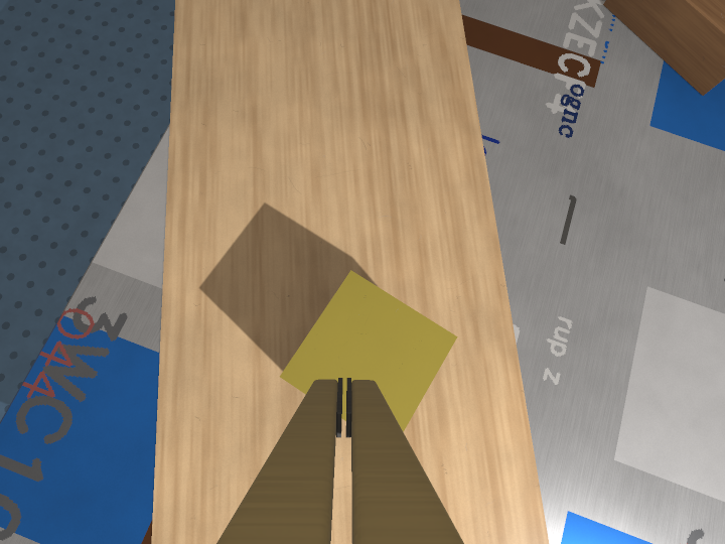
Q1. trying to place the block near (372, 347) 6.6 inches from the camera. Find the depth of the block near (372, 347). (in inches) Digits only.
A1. 8.5

